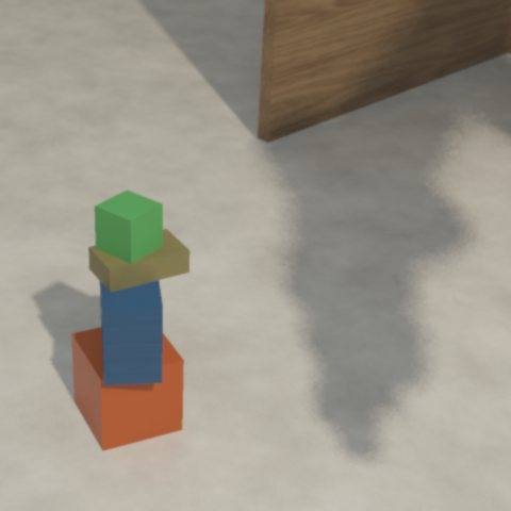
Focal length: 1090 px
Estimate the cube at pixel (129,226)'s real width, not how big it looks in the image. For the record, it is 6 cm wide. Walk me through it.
Actual size ≈ 6.0 cm (from the question)
So the width is 6.0 cm.
